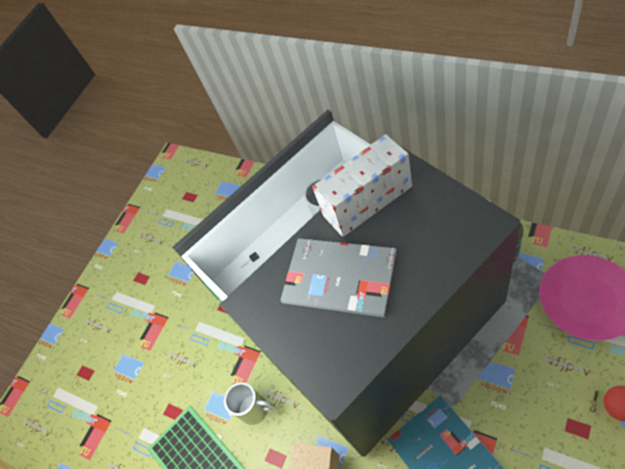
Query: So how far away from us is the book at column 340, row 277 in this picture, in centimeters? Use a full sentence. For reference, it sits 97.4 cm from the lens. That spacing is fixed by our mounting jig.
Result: The book at column 340, row 277 has a depth from the camera of 97.4 cm.
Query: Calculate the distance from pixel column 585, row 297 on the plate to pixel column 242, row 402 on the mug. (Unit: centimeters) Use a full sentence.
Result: Taking depth into account, pixel column 585, row 297 on the plate and pixel column 242, row 402 on the mug are 79.9 cm apart.
